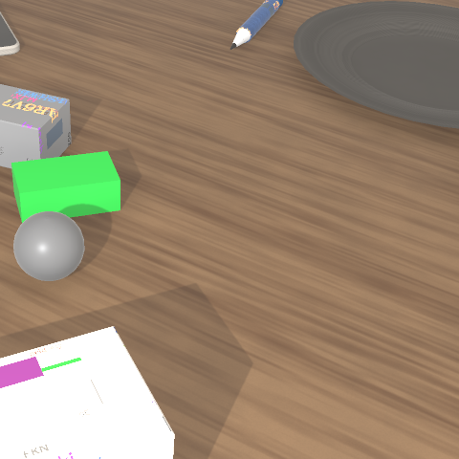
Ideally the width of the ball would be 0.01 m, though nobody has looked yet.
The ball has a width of 0.04 m.
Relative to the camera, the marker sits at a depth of 0.76 m.
